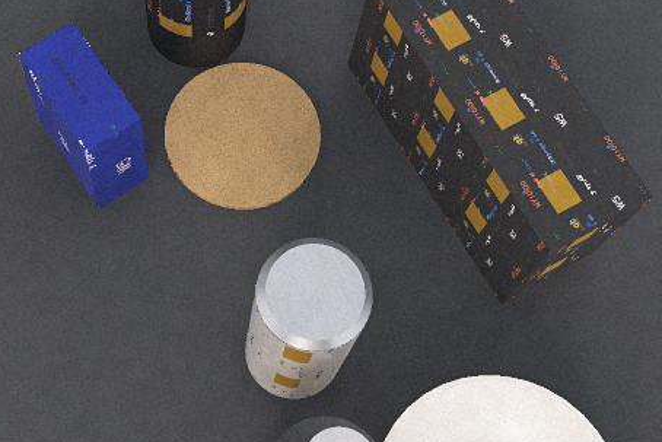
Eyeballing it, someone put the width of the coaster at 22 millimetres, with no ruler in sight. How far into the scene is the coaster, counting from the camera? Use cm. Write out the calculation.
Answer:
True size ≈ 9.1 cm
Edges: (165, 136), (320, 136)
Apparent size = 320 - 165 = 155 px
Focal length ≈ 1170 px
Distance = focal length * true size / apparent size = 1170 * 9.1 / 155 = 68.7 cm
